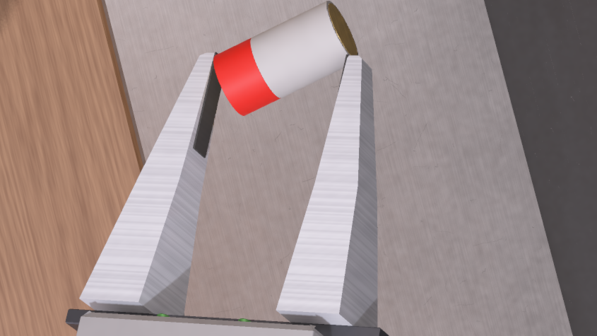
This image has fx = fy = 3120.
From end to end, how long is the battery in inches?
2.1 inches.
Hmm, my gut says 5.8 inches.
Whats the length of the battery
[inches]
2.1 inches.
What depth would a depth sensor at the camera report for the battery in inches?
46.8 inches.
